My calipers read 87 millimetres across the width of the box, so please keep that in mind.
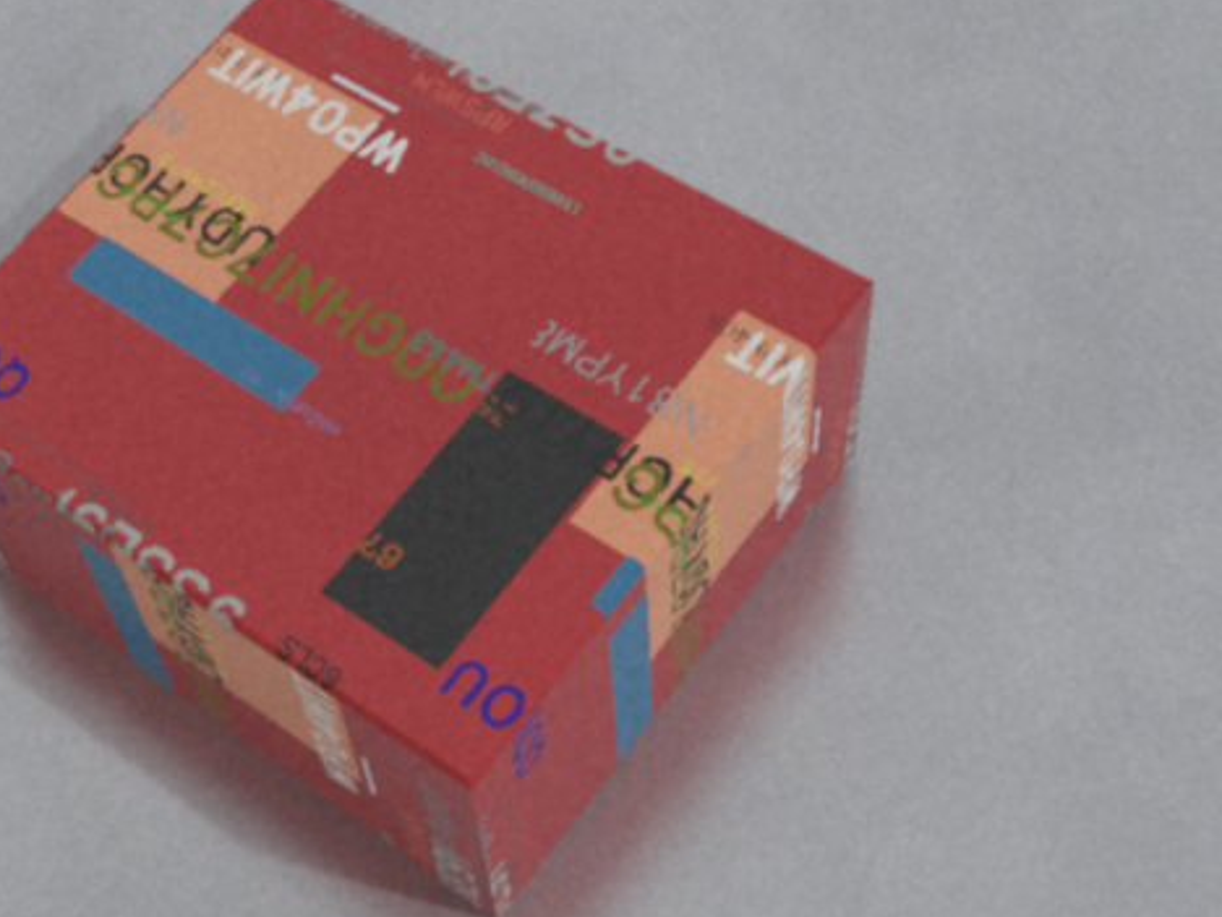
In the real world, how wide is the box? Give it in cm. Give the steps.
Real span: about 8.7 cm (from the question)
So the width is 8.7 cm.
